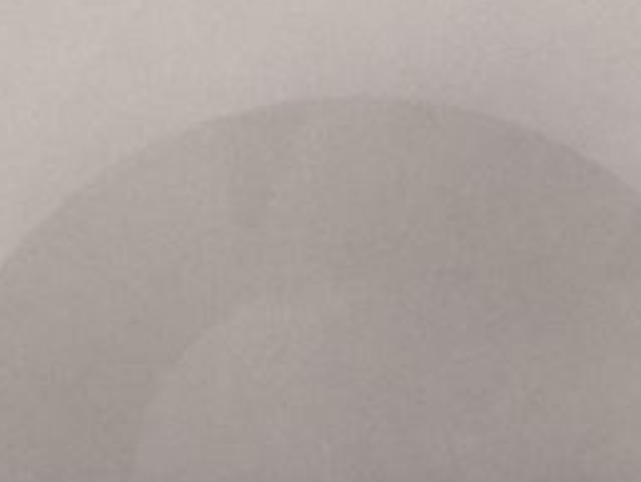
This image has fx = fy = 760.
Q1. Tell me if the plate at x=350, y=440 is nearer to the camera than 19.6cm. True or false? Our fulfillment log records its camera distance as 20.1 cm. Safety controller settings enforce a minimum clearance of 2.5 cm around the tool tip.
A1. false

